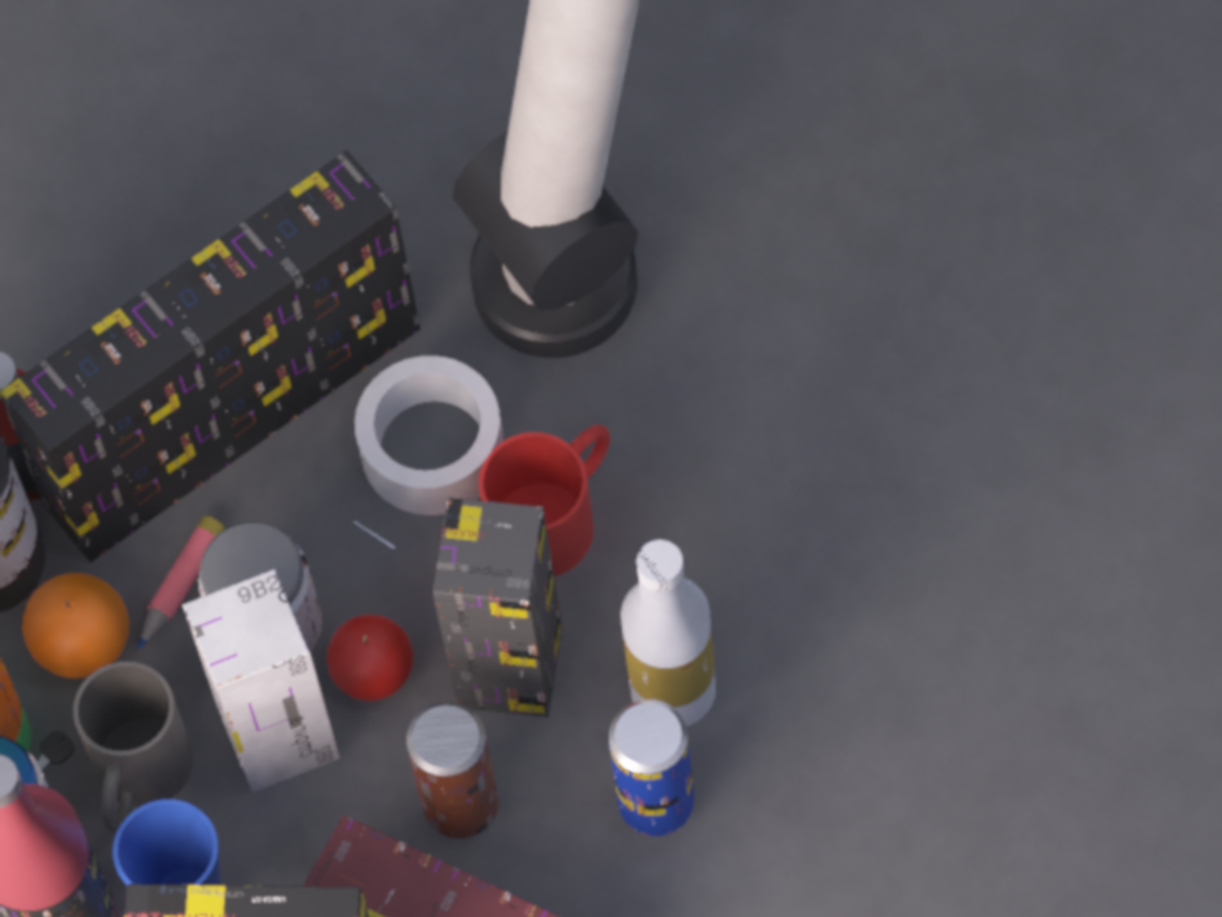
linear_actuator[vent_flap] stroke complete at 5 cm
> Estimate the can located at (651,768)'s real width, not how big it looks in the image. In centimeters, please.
5 cm
